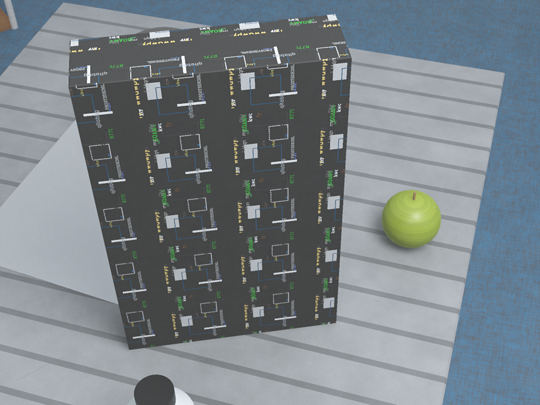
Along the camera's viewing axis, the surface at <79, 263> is 0.881 m out.
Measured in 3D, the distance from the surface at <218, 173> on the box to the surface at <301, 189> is 0.071 m.
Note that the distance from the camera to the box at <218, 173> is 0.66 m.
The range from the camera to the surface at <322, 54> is 0.604 m.
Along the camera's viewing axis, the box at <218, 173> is 0.66 m out.
